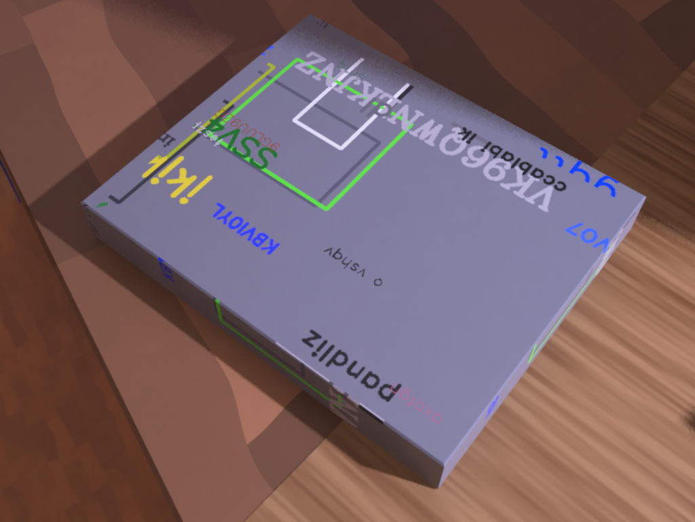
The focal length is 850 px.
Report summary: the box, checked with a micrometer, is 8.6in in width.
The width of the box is 8.6in.
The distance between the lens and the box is 16.1in.
